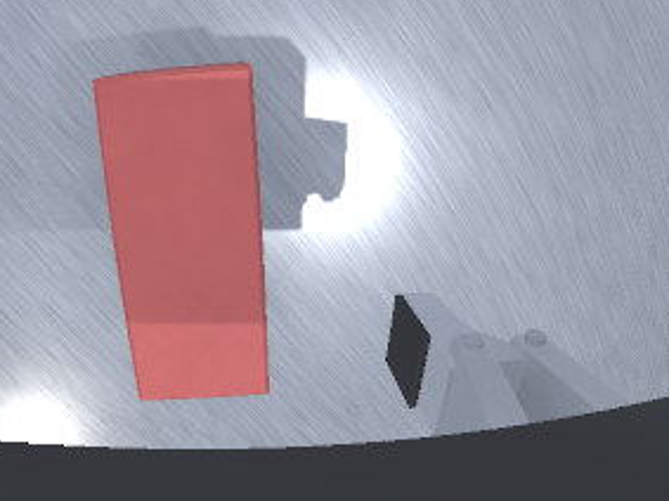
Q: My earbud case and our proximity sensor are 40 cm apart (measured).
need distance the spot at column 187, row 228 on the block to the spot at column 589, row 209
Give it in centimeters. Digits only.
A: 18.5
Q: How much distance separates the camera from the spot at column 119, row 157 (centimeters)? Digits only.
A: 13.2
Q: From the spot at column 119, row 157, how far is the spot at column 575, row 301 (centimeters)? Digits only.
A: 21.9
